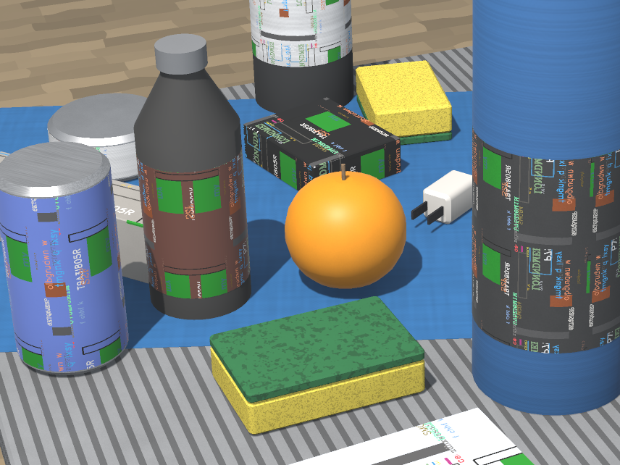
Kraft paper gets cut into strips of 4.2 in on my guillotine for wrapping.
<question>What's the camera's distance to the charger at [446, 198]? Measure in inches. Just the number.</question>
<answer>45.1</answer>
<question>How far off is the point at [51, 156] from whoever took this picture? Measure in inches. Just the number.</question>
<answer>38.9</answer>
